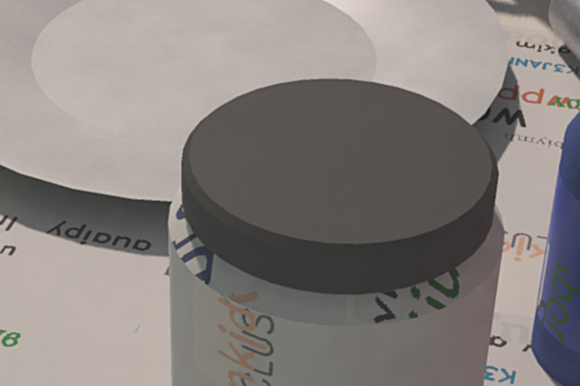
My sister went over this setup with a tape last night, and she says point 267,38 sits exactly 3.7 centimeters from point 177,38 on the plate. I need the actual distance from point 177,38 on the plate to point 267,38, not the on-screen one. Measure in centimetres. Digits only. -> 3.7
